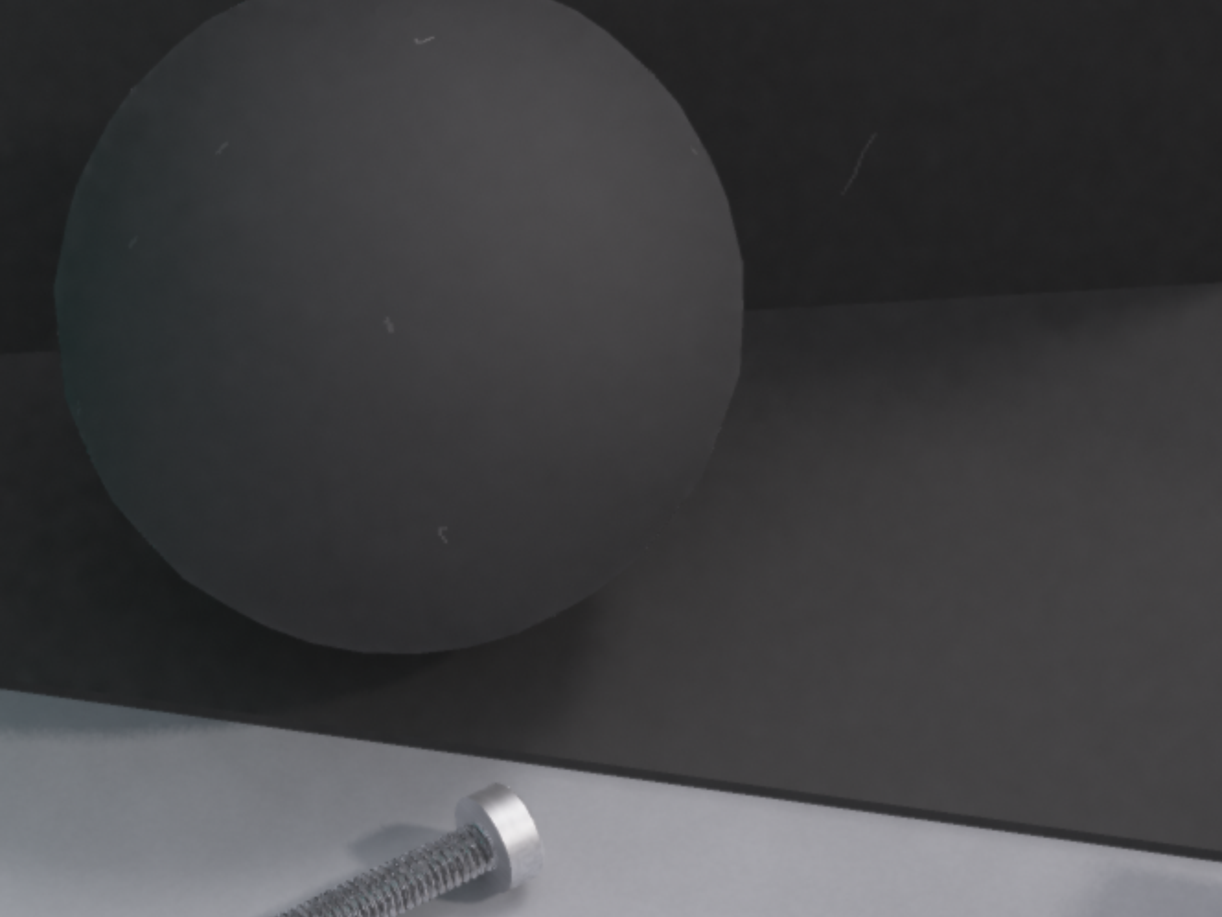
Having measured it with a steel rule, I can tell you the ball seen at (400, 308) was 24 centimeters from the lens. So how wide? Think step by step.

Distance from the camera: about 24.0 cm (given)
Endpoints: (92, 461), (708, 154)
Size in the image = sqrt((708 - 92)^2 + (461 - 154)^2) = 688 px
Focal length: about 3400 px
Physical size = distance from the camera * size in the image / focal length = 24.0 * 688 / 3400 = 4.9 cm
